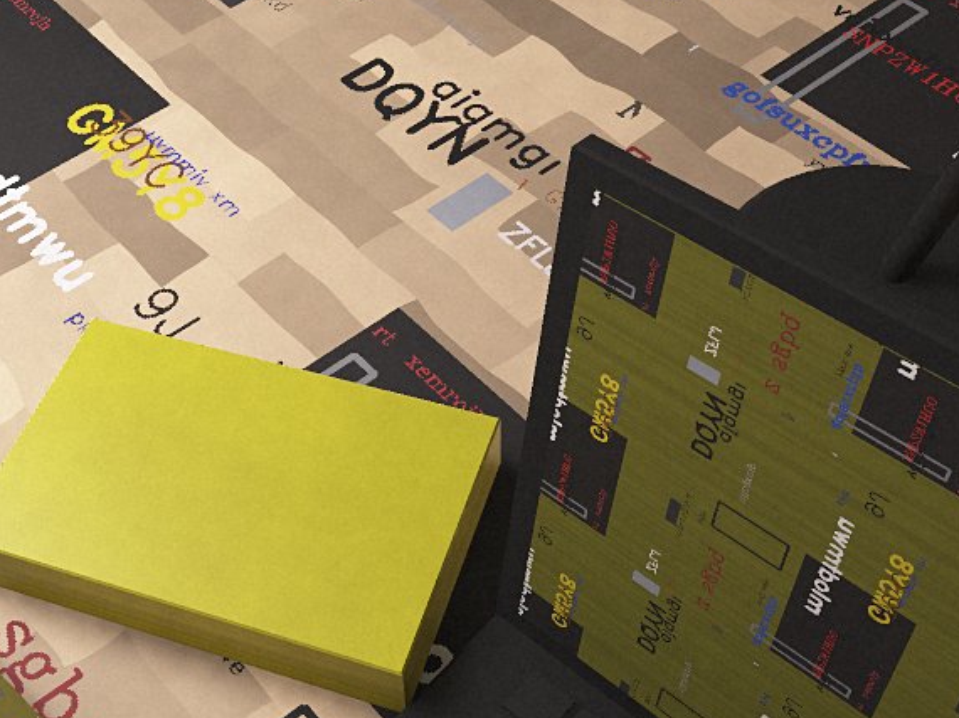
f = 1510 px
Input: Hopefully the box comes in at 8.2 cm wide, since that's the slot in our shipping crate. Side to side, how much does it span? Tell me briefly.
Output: The width across the box works out to 10.8 cm.
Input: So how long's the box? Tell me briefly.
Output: The longest visible dimension of the box is 16.4 cm.
